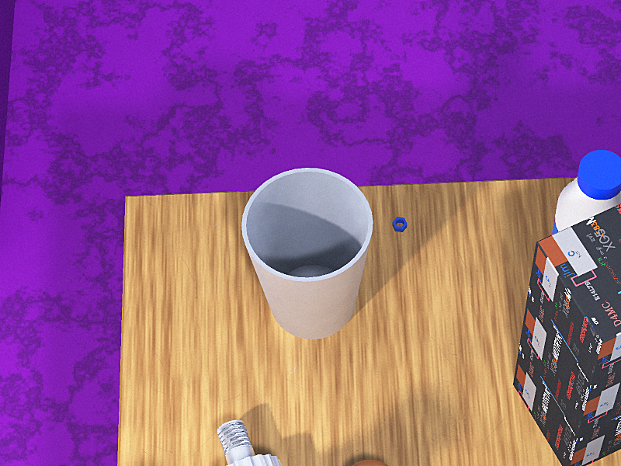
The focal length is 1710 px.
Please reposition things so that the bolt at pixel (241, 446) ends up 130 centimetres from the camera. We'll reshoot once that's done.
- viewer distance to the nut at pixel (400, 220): 125.9 centimetres
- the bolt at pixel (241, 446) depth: 114.1 centimetres
